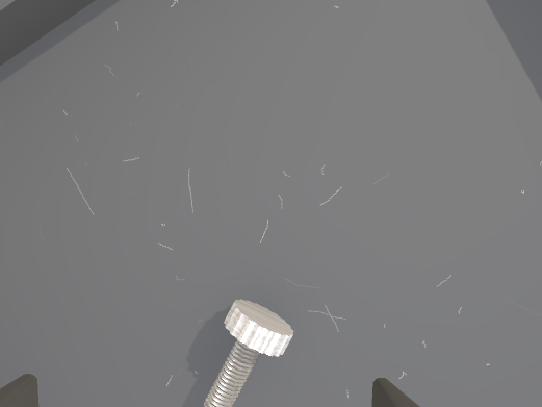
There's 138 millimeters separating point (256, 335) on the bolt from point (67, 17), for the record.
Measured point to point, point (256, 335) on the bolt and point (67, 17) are 138 millimeters apart.
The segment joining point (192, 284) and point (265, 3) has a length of 112 millimeters.
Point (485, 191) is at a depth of 173 millimeters.
